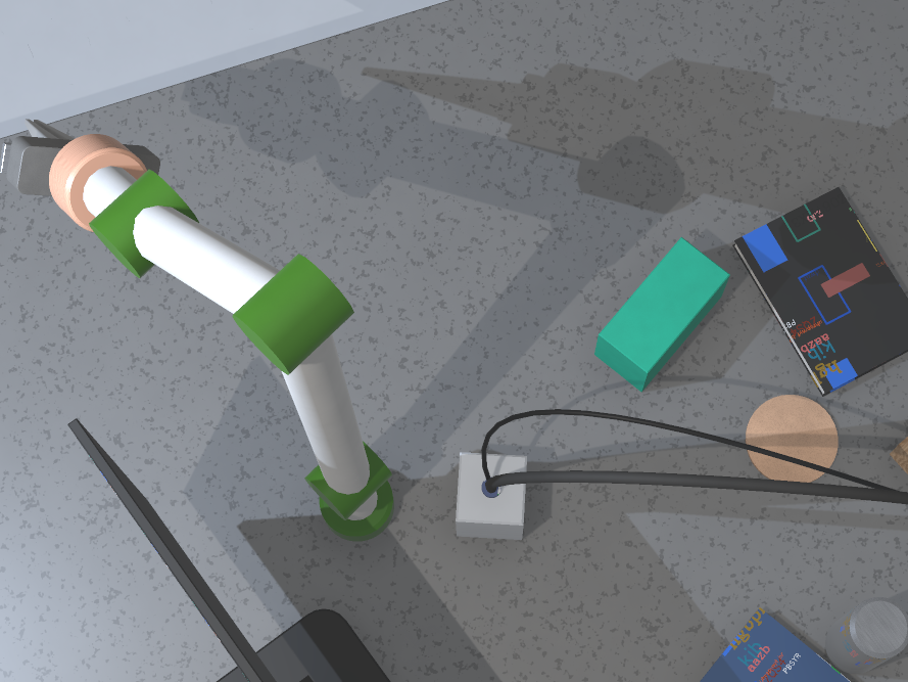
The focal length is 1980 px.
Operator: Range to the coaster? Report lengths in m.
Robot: 1.88 m
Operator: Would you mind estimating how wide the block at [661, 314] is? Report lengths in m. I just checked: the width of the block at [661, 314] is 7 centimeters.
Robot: 0.07 m
